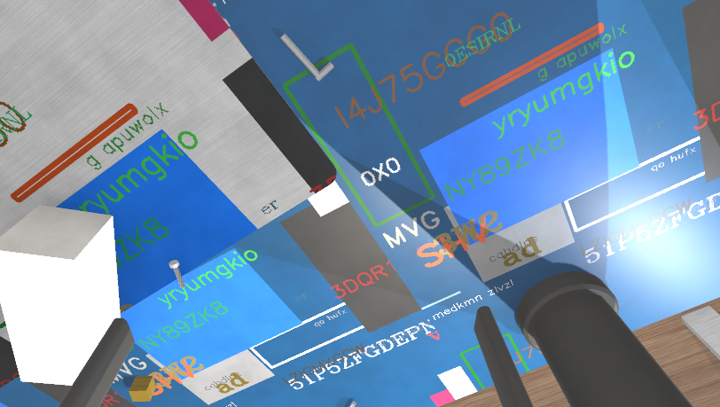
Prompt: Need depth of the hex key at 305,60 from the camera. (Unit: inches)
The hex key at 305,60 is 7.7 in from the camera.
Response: 7.7 in

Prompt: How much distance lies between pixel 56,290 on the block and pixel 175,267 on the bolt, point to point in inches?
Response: 2.3 in

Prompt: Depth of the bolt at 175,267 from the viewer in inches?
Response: 9.7 in

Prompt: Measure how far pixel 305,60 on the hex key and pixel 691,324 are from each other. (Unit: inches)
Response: 50.9 in

